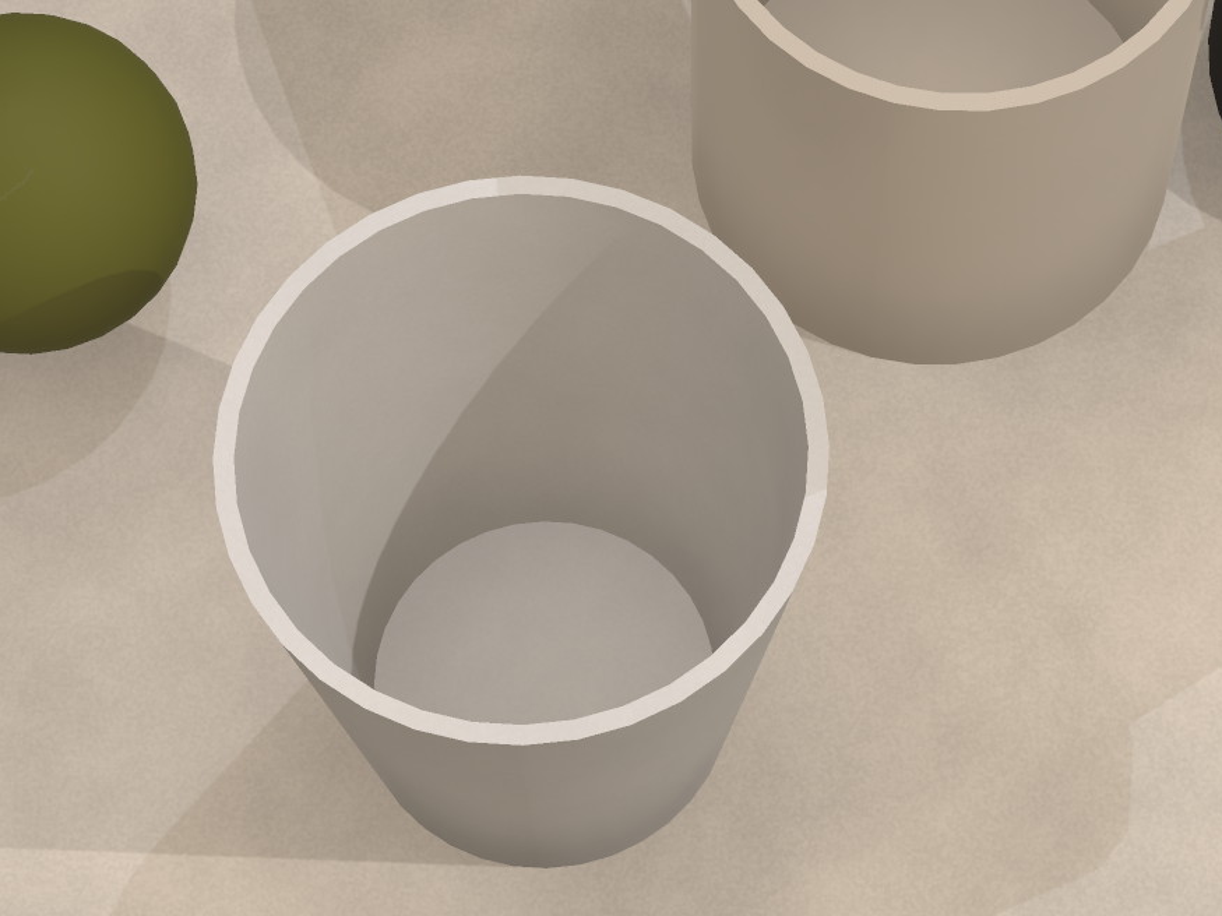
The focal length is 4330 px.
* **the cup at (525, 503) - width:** 8.8 cm
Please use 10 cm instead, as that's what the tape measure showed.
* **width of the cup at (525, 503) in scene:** 10 cm
